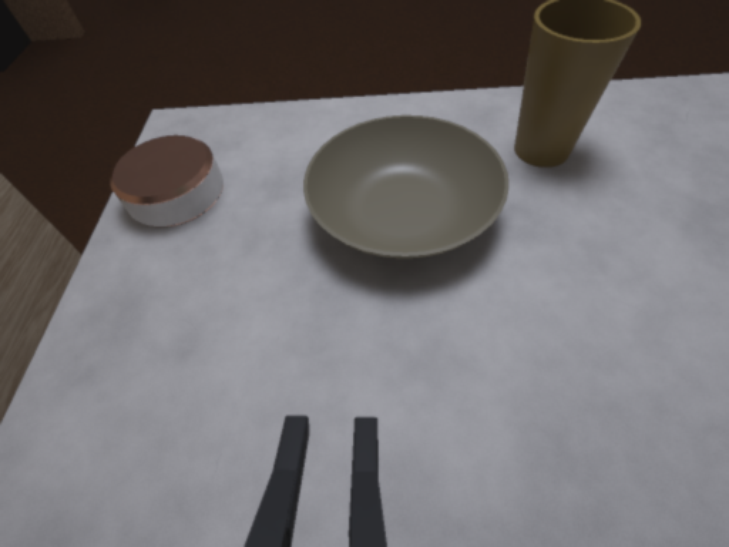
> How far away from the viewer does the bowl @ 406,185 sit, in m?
Roughly 0.359 m from the viewpoint.
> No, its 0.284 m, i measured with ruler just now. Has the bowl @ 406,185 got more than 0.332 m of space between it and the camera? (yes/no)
No
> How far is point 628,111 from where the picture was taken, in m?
It's 0.32 m away.
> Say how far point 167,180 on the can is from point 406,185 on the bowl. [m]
Straight line: 0.155 m.
